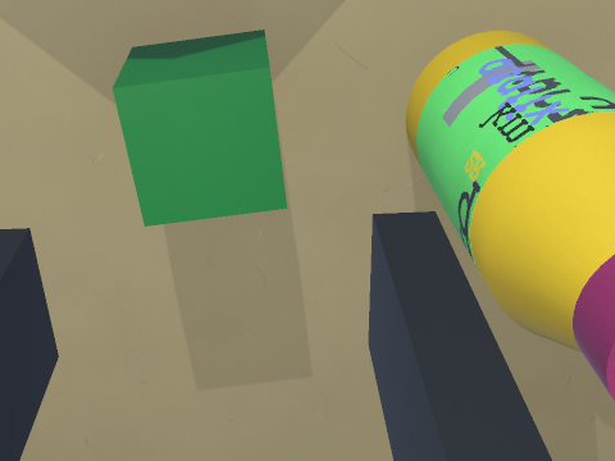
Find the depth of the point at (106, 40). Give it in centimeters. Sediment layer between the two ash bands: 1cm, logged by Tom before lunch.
19.3cm
